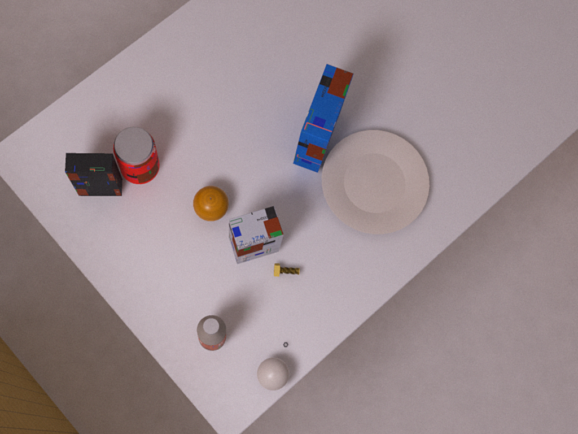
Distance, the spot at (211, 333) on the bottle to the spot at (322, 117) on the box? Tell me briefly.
Looks like 0.48m.
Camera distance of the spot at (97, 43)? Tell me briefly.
It's about 2.96m away.
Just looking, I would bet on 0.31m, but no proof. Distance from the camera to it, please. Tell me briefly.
Roughly 2.96m from the viewpoint.
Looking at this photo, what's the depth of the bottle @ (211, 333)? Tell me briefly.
Estimated at 1.67m.
